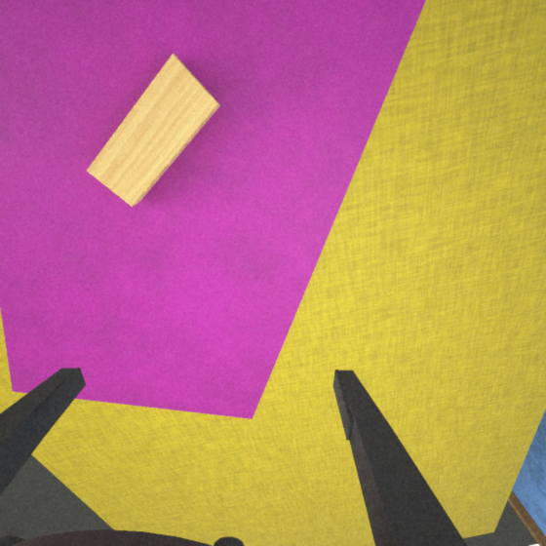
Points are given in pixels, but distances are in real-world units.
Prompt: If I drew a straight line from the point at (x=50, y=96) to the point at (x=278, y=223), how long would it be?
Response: 182 millimetres.

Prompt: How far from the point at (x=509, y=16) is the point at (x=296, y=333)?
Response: 301 millimetres.

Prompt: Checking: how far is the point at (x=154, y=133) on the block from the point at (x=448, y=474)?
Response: 651 millimetres.

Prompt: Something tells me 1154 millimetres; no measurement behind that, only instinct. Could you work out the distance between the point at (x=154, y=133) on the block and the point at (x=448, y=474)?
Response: 651 millimetres.

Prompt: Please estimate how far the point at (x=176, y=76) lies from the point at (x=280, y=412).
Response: 367 millimetres.

